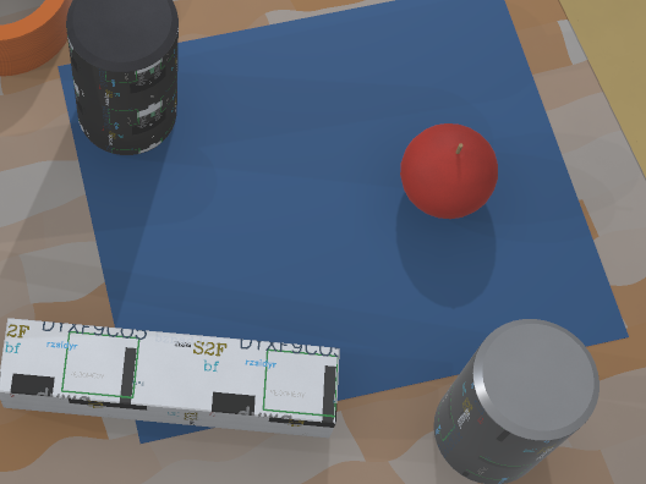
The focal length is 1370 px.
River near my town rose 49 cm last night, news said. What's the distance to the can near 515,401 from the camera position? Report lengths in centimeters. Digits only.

73

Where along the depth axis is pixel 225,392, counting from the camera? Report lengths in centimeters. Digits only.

80

